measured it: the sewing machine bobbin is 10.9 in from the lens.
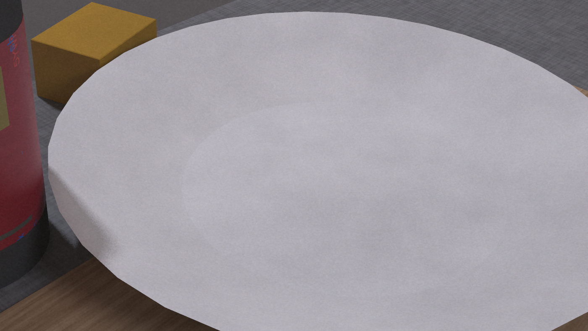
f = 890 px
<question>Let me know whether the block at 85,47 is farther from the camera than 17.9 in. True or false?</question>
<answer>false</answer>
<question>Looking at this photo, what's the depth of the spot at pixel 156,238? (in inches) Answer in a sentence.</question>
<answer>The spot at pixel 156,238 has a depth from the camera of 11.4 in.</answer>
